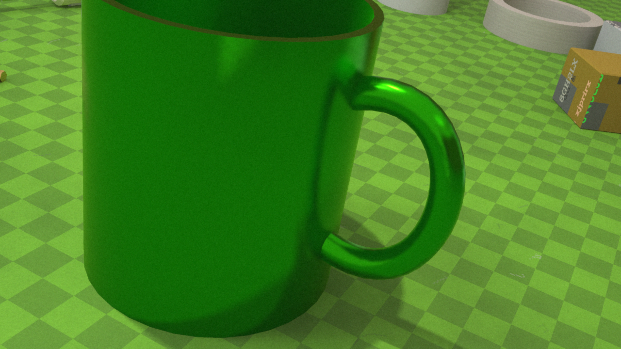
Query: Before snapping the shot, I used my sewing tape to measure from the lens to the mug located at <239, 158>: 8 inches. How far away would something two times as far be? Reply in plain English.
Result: It works out to 16 inches.
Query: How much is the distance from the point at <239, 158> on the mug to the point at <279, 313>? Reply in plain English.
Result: It comes to 3 inches.
